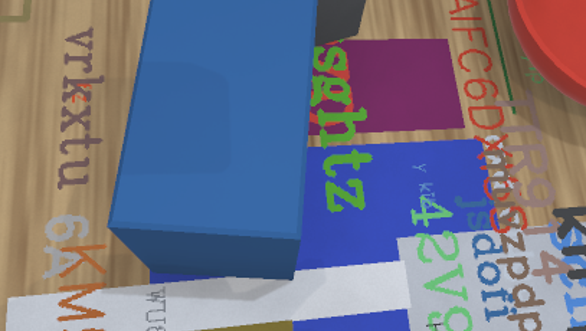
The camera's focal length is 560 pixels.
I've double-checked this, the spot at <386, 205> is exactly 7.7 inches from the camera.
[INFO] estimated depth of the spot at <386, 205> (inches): 7.7
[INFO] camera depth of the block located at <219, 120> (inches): 5.7
